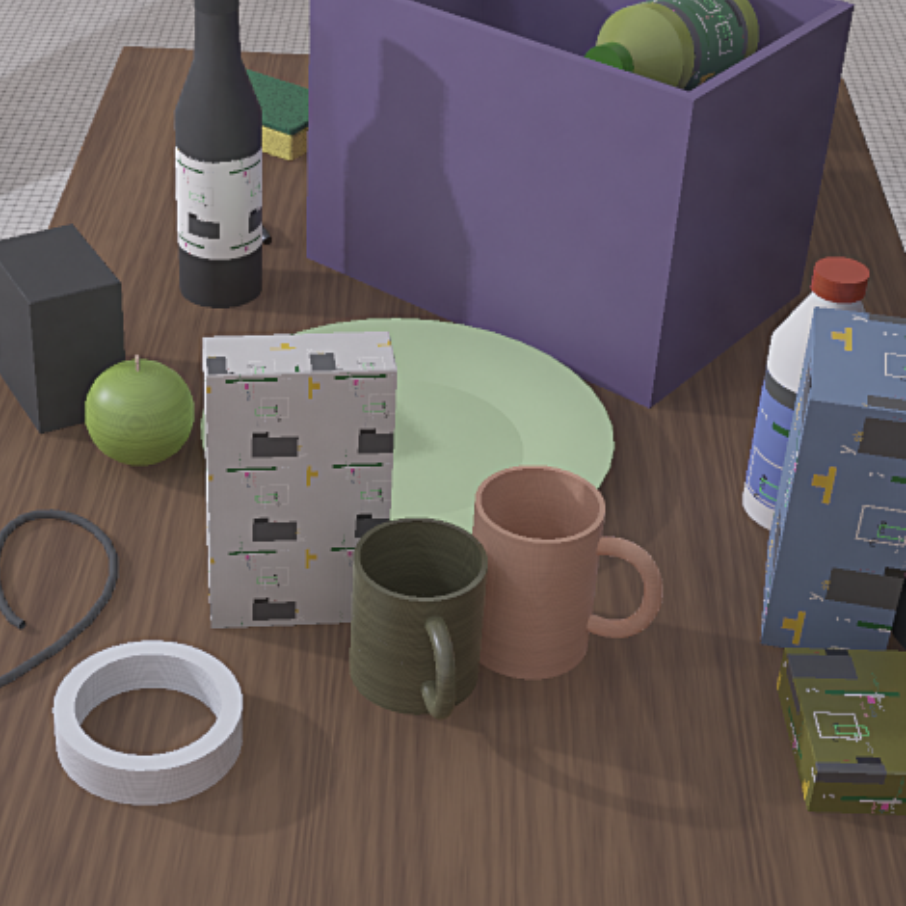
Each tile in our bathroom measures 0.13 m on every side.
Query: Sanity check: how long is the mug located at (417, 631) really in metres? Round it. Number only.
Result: 0.1
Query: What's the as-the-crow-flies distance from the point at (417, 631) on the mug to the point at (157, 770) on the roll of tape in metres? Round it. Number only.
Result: 0.15
